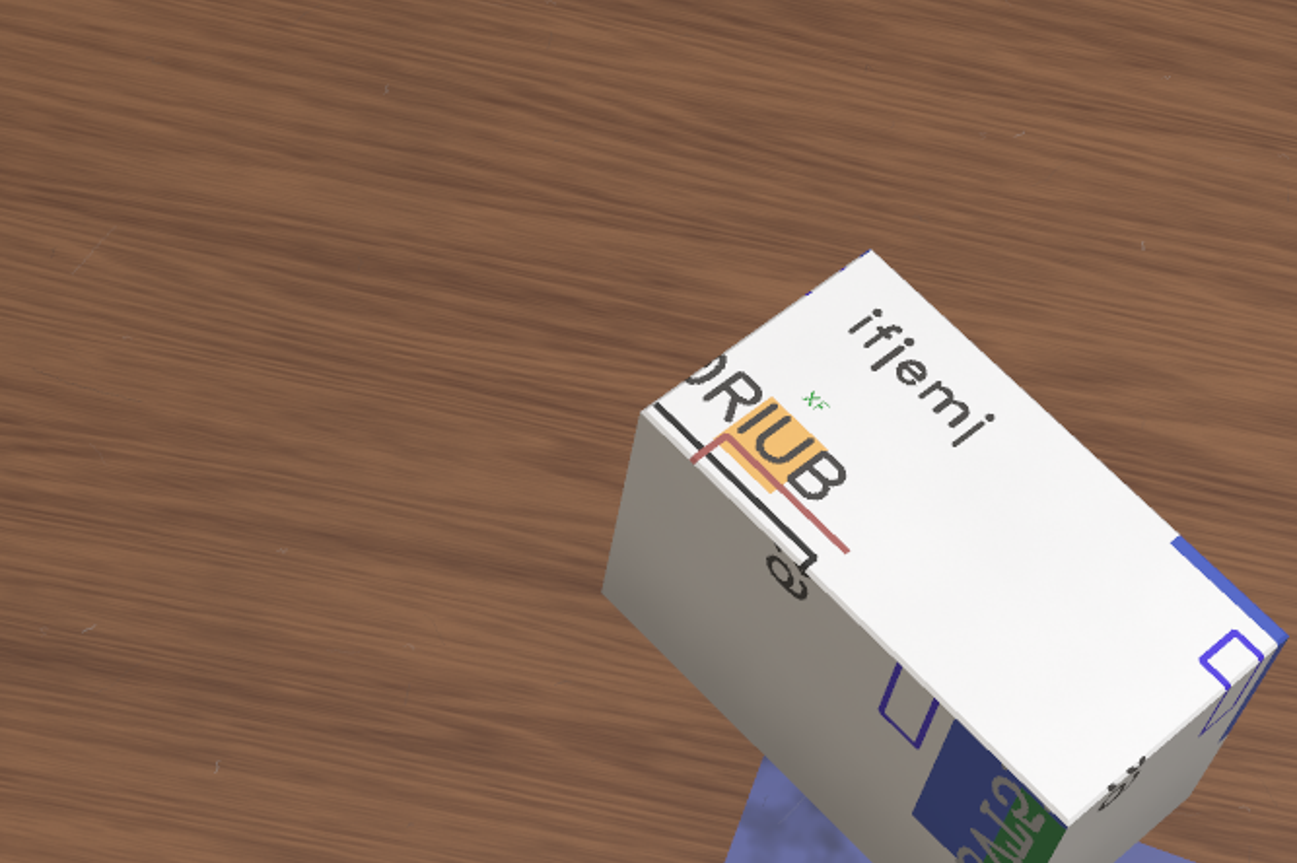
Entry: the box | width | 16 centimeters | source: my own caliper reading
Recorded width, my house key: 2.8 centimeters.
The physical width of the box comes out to 16 centimeters.
